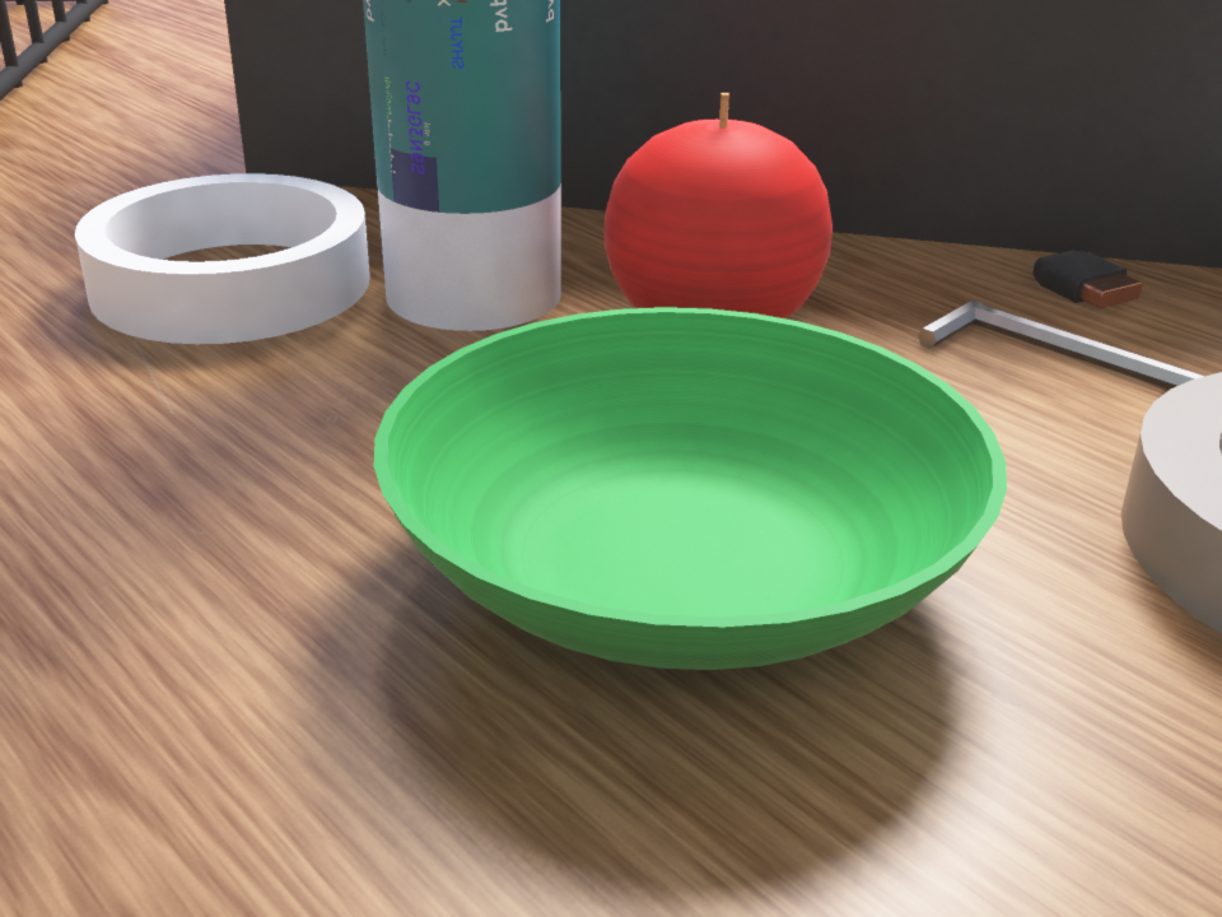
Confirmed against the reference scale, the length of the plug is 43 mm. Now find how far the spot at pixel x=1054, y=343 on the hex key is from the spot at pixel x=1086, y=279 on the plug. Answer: 56 mm
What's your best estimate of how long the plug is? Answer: 43 mm
